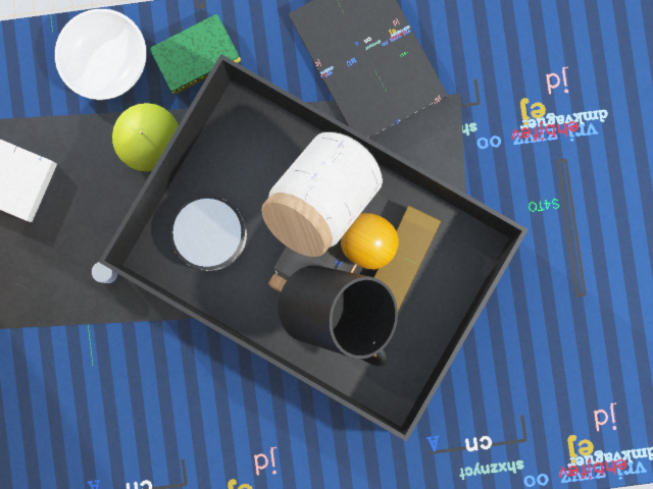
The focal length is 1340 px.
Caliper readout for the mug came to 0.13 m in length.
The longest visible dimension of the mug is 0.13 m.
